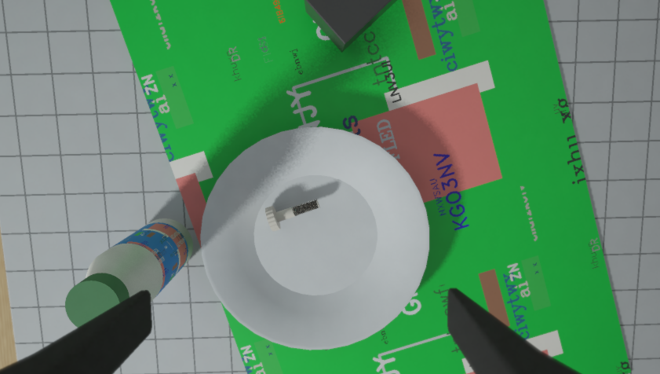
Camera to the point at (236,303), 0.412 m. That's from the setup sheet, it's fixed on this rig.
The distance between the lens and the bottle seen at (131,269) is 0.316 m.
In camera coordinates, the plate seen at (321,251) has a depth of 0.424 m.
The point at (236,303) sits 0.412 m from the camera.
